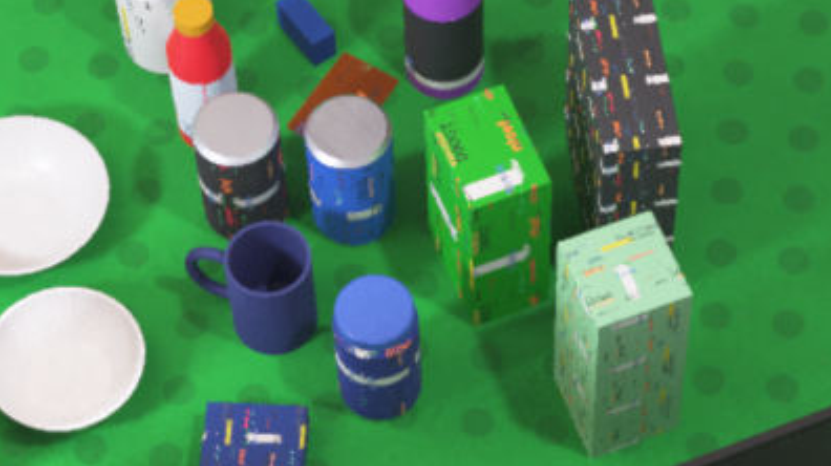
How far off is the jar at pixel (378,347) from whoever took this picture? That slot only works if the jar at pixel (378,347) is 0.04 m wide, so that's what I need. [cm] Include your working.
Physical span ~ 5.9 cm
Endpoints: (336, 349), (417, 345)
Apparent span = sqrt((417 - 336)**2 + (349 - 345)**2) = 81 px
Focal length ~ 2940 px
Depth = focal length * physical span / apparent span = 2940 * 5.9 / 81 = 214.1 cm
